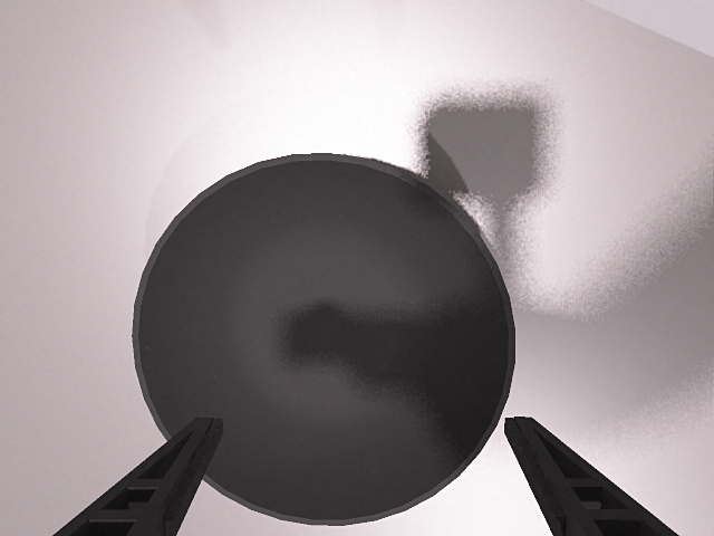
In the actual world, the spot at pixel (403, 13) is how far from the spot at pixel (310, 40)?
roughly 4.6 centimeters
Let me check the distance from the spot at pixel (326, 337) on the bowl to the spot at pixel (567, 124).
roughly 15.8 centimeters
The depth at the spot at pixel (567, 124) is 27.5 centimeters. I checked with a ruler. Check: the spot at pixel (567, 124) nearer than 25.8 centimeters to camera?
no
